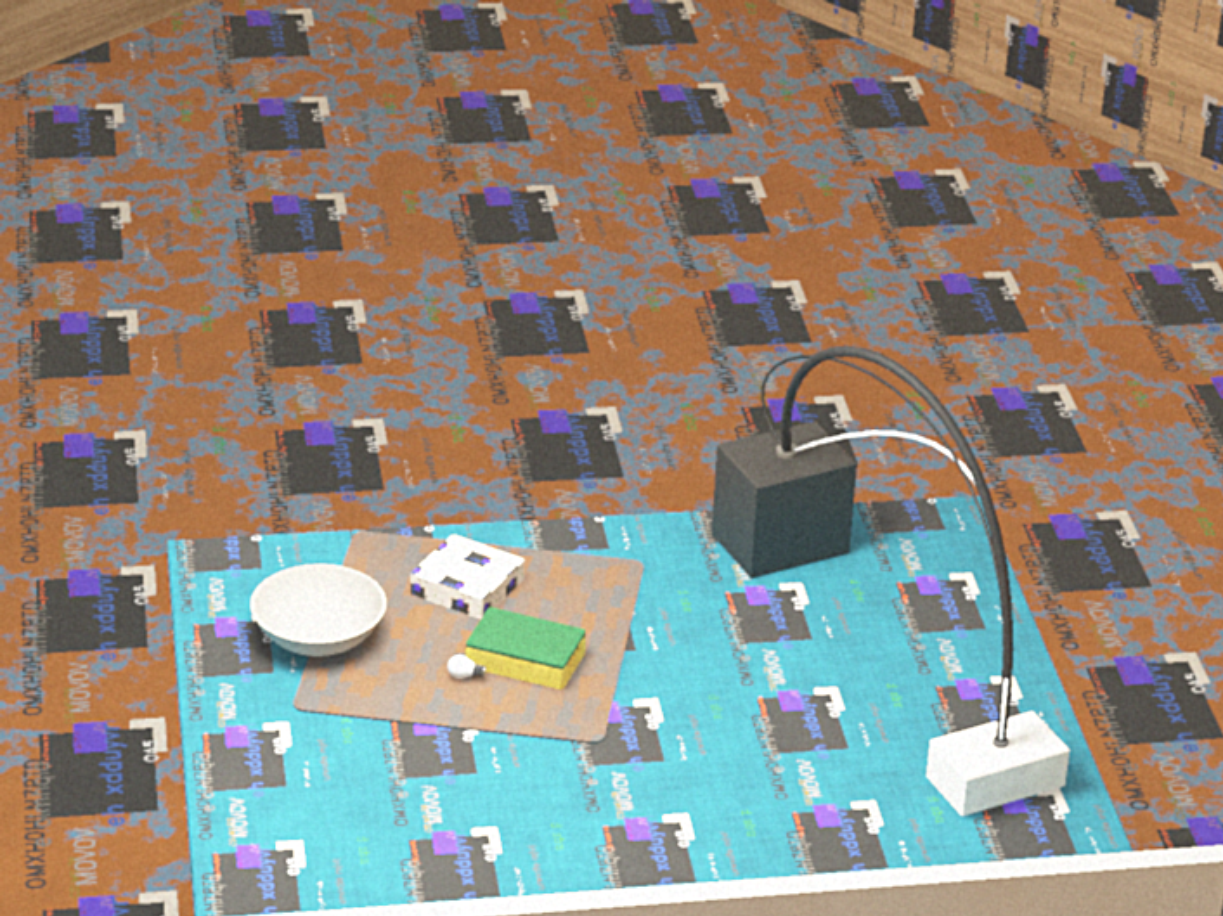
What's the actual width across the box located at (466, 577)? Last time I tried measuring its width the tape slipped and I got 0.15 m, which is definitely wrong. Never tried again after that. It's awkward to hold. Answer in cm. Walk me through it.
Depth ≈ 352.2 cm
Edges: (422, 561), (509, 592)
Span in pixels = √((509 - 422)² + (592 - 561)²) = 92 px
Focal length ≈ 3430 px
Physical span = depth · span in pixels / focal length = 352.2 · 92 / 3430 = 9.4 cm
